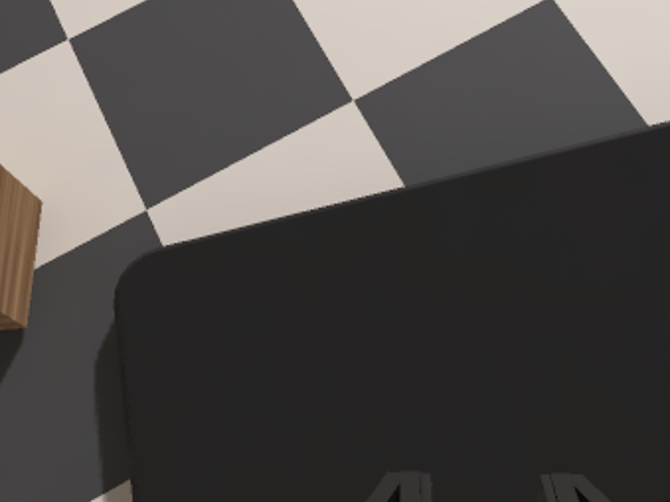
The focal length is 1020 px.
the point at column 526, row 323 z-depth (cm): 20.8
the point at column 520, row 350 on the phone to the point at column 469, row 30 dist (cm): 8.2
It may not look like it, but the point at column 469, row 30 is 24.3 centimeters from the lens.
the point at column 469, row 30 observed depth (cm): 24.3
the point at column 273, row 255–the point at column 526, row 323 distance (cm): 5.6
